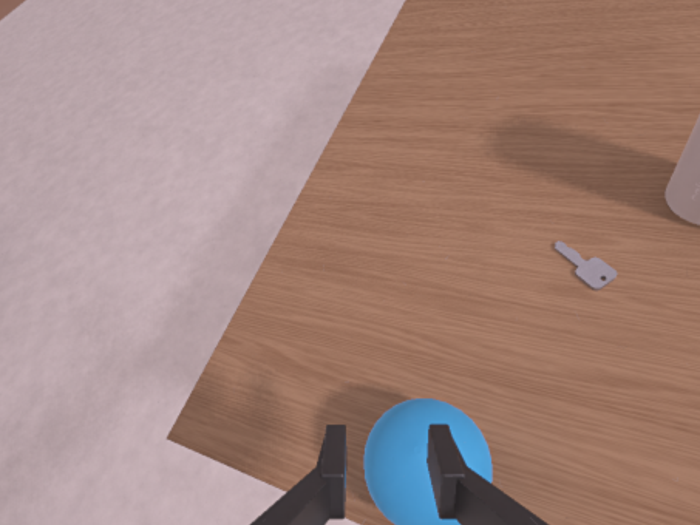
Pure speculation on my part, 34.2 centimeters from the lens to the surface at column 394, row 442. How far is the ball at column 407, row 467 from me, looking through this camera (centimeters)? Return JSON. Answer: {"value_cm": 19.9}
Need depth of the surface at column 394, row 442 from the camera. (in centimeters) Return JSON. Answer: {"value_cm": 20.8}
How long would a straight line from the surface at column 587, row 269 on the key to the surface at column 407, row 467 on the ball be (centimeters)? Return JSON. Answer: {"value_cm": 18.9}
